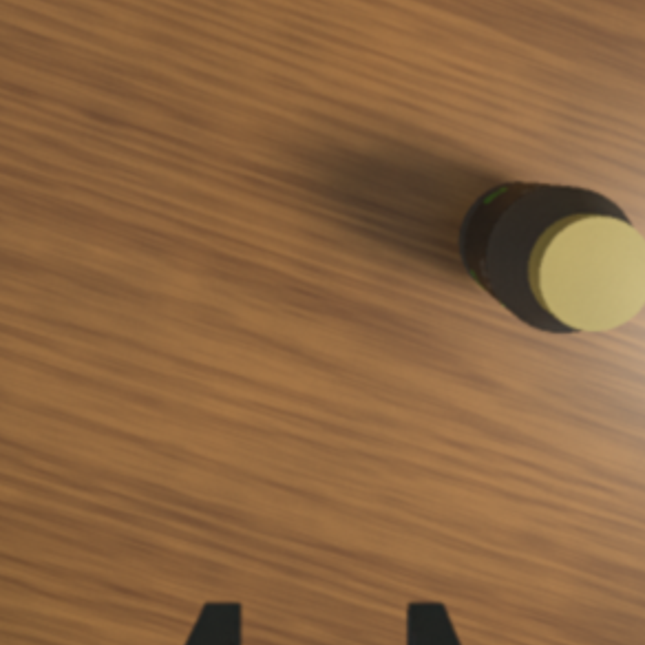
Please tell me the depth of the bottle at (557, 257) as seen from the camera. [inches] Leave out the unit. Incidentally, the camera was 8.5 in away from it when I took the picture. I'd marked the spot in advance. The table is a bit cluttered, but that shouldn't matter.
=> 8.5
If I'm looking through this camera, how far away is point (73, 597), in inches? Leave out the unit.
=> 13.5
